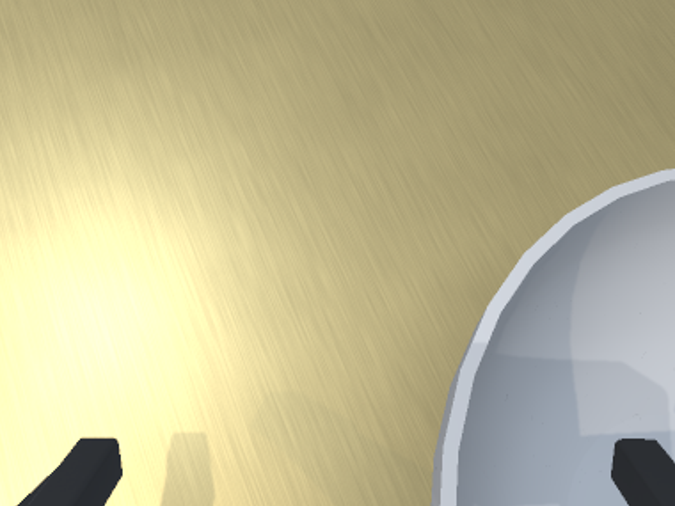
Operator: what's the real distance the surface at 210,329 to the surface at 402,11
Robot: Around 147 millimetres.
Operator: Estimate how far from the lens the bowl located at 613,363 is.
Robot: Around 182 millimetres.
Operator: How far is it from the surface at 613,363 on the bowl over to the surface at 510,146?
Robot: Around 84 millimetres.
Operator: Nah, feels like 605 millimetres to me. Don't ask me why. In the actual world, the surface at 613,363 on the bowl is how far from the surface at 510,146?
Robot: Around 84 millimetres.
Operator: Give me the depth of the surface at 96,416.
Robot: Around 162 millimetres.
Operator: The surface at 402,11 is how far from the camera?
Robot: Around 239 millimetres.
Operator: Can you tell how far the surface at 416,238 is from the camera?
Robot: Around 199 millimetres.
